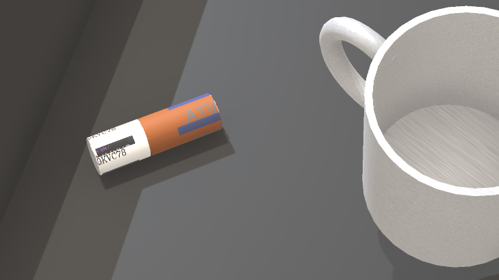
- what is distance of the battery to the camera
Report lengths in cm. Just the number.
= 54.2
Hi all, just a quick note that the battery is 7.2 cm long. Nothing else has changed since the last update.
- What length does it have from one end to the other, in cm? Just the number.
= 7.2
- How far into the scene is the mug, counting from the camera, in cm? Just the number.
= 49.5
